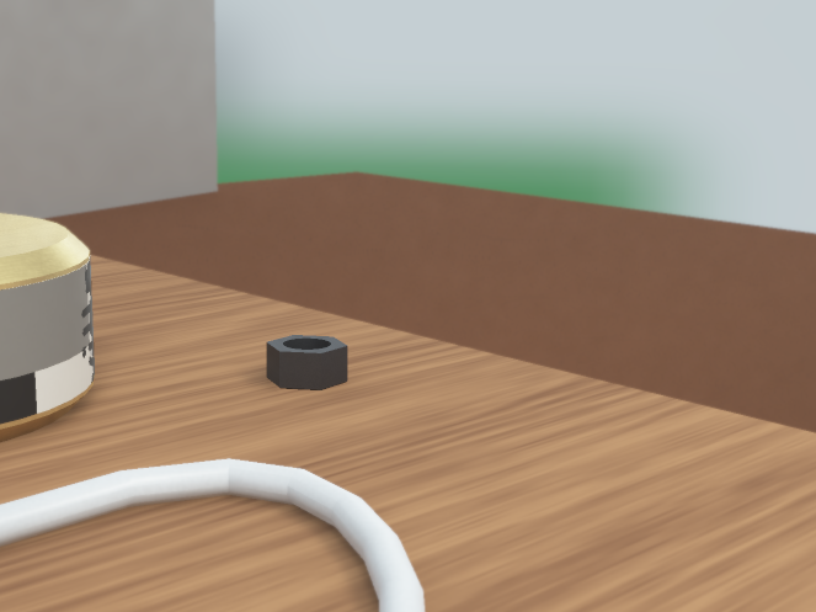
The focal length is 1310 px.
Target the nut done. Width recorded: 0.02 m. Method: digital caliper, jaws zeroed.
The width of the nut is 0.02 m.
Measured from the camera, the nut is 0.32 m away.
